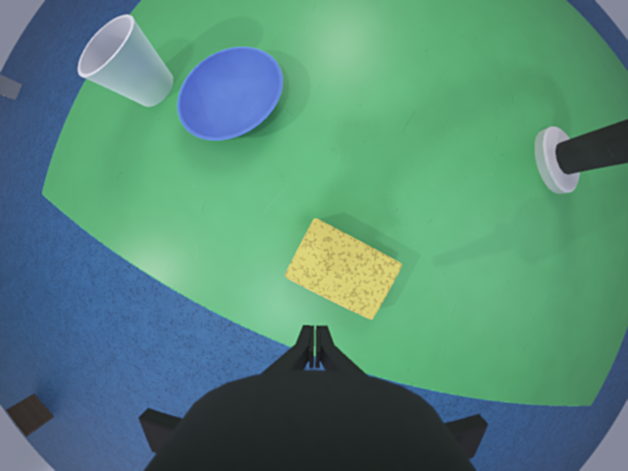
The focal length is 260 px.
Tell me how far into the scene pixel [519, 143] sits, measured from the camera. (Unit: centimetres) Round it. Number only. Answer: 23
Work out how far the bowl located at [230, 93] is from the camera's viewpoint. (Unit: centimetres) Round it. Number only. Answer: 23
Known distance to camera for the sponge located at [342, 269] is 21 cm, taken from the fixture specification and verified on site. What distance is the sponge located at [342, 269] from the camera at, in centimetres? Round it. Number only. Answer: 21
